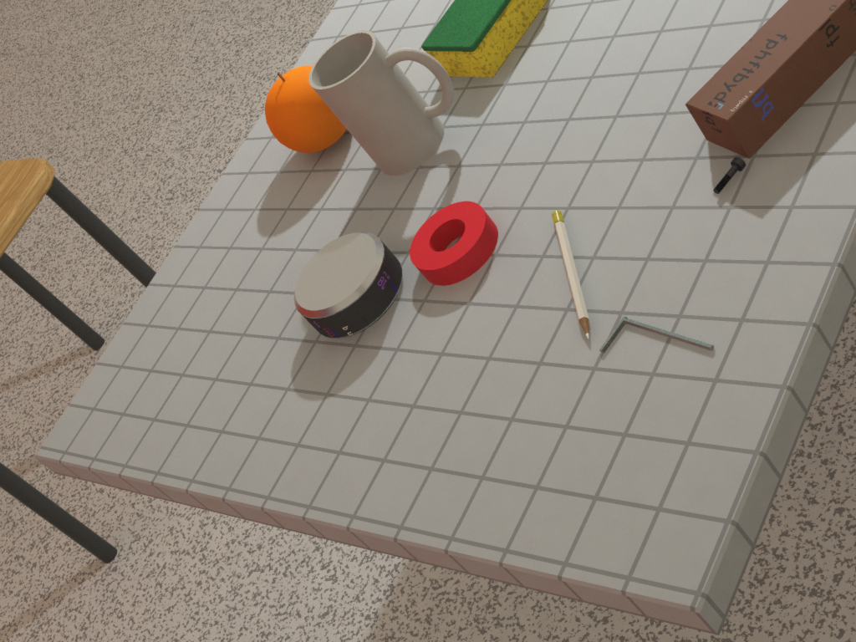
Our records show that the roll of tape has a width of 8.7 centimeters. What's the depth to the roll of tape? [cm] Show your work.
Physical size = 8.7 cm, as given
Edge pixels: (420, 270), (488, 216)
Size in pixels = sqrt((488 - 420)**2 + (270 - 216)**2) = 87 px
Focal length ~ 1370 px
Distance = focal length * physical size / size in pixels = 1370 * 8.7 / 87 = 137.0 cm
